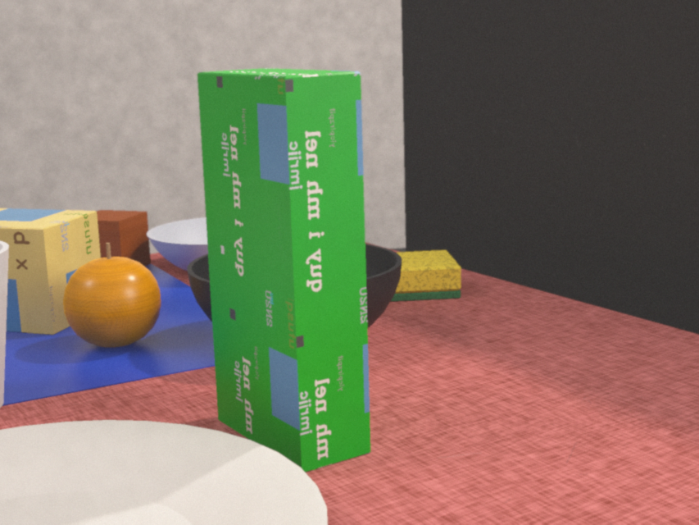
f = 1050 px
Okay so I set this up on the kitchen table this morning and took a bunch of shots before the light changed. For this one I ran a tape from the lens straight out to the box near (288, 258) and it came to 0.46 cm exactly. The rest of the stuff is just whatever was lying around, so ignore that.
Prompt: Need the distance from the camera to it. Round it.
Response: I think there's been a mix-up: it looks like 0.46 m, not 0.46 cm.

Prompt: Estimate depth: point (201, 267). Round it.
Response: Around 0.69 m

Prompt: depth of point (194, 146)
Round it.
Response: Around 4 m

